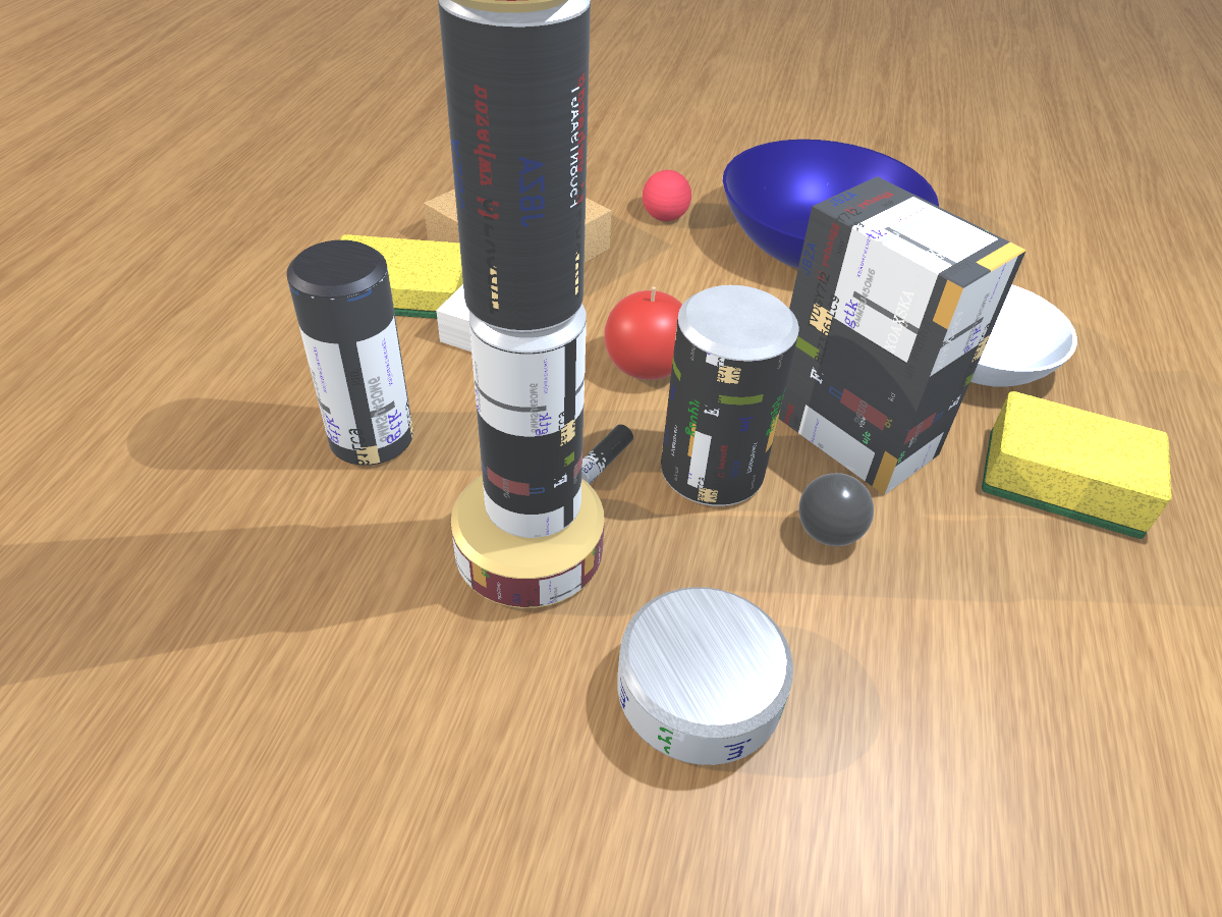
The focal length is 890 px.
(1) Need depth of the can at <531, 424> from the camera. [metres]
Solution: 0.418
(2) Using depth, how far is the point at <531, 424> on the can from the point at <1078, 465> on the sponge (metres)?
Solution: 0.339
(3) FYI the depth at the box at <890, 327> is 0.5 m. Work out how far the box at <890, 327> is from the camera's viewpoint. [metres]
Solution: 0.5
